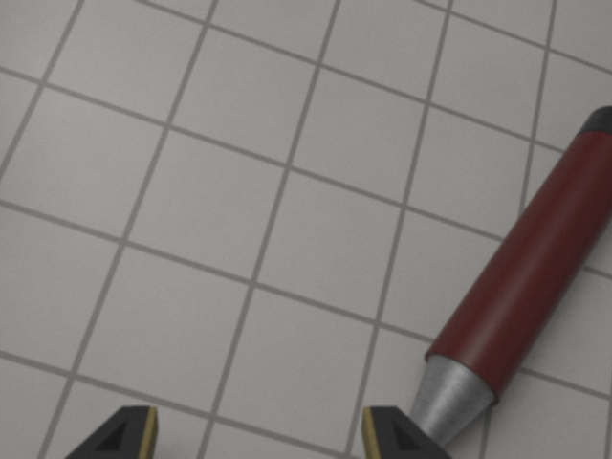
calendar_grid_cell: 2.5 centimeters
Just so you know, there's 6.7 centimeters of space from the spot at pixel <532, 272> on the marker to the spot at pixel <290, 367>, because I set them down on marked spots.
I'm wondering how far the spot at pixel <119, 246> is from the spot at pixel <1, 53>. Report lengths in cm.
6.4 centimeters
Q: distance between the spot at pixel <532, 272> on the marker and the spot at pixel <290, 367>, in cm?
6.7 centimeters
